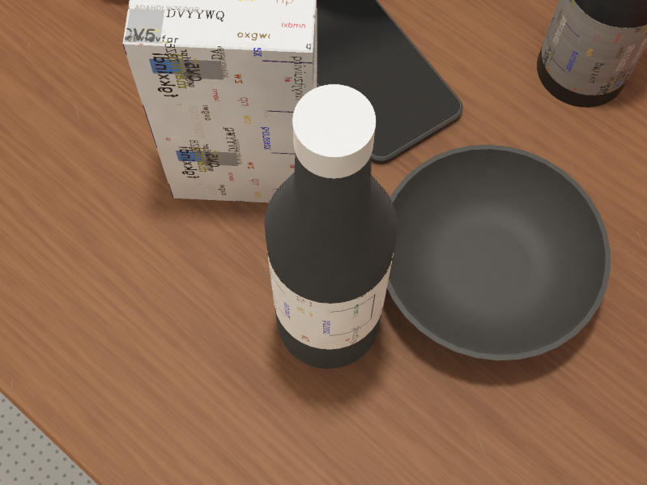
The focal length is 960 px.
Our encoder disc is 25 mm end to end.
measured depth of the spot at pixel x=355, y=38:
624 mm
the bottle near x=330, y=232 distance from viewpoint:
394 mm
